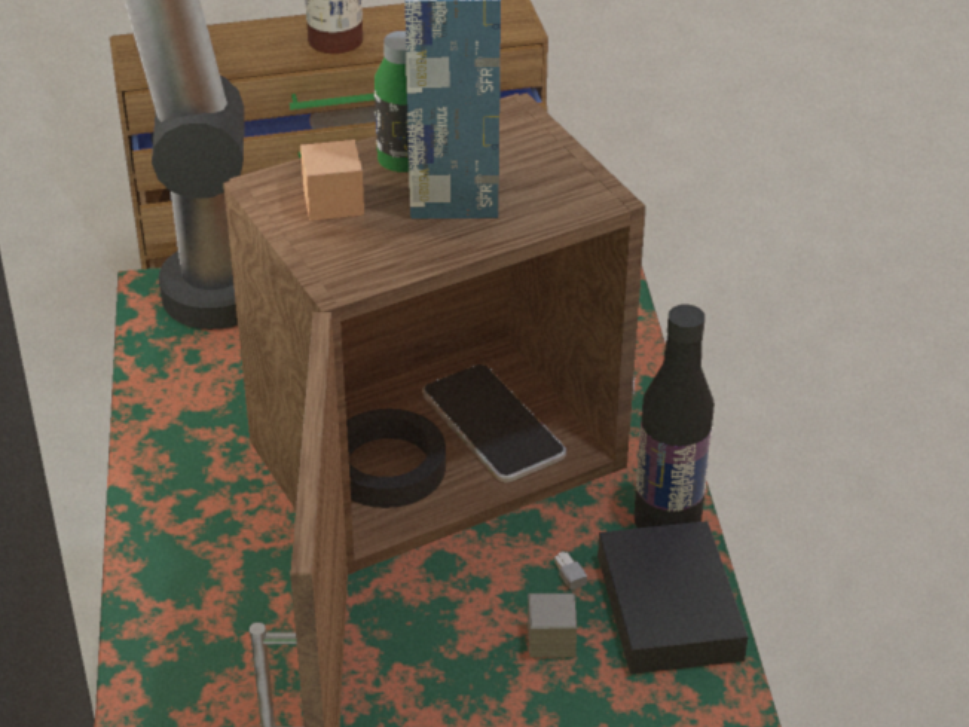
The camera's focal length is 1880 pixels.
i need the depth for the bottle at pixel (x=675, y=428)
It's roughly 5.1 feet from the lens.

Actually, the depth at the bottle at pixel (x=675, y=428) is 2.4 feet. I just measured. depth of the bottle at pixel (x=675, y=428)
That's 2.4 feet.

